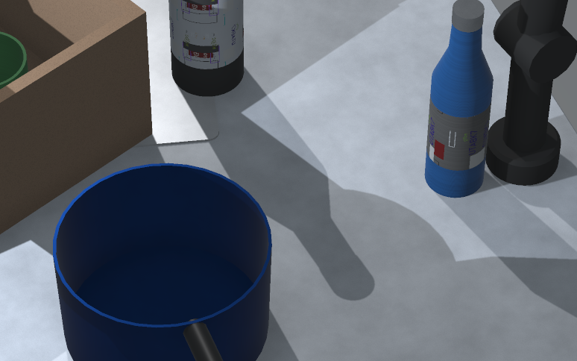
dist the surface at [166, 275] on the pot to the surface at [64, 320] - 0.13 m
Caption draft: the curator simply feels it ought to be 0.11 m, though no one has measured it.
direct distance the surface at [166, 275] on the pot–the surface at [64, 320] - 0.13 m
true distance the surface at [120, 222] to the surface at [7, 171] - 0.12 m
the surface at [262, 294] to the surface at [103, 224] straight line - 0.19 m
